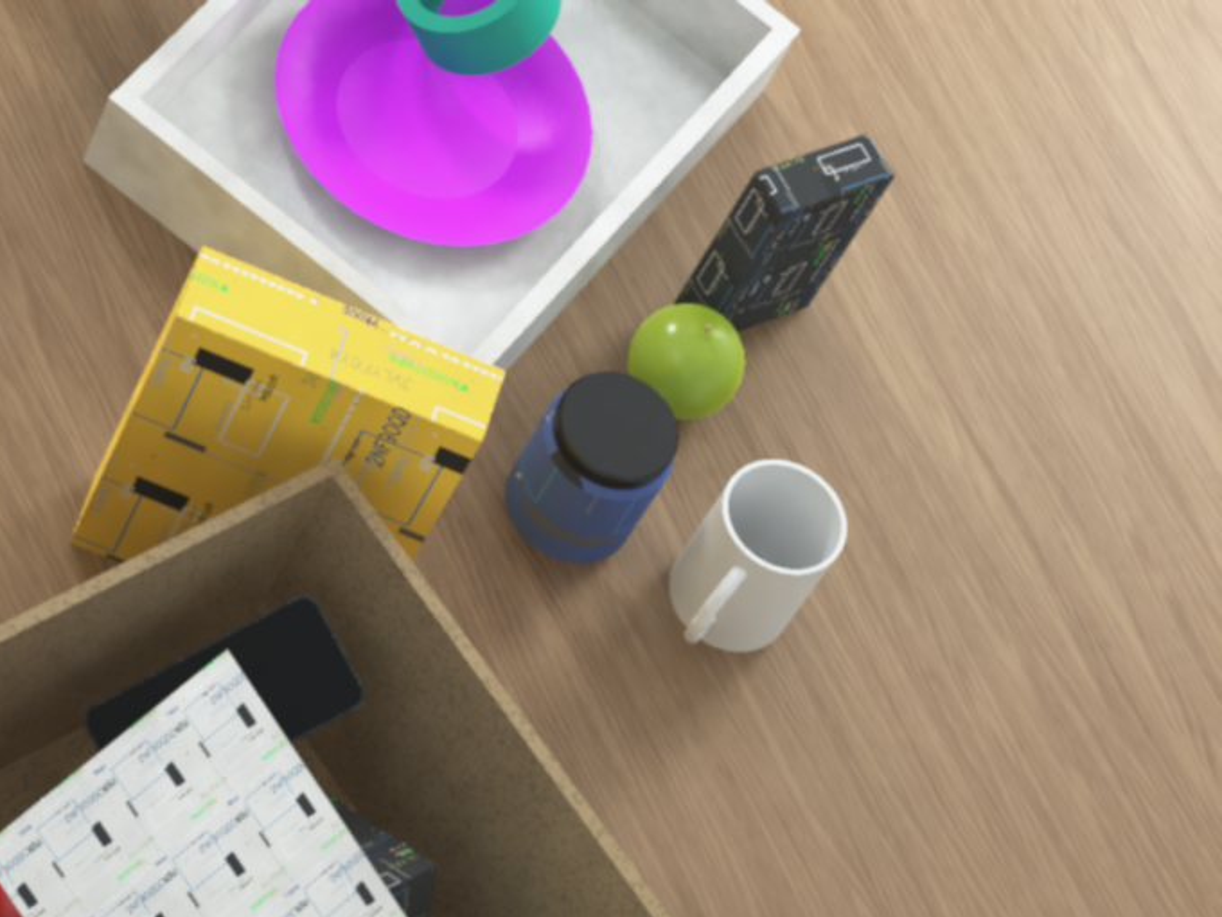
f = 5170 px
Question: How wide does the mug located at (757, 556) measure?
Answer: 0.08 meters.

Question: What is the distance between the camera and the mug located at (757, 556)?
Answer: 3.38 meters.

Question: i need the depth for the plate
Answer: 3.47 meters.

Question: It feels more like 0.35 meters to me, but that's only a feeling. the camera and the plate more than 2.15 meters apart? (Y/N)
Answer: Y.

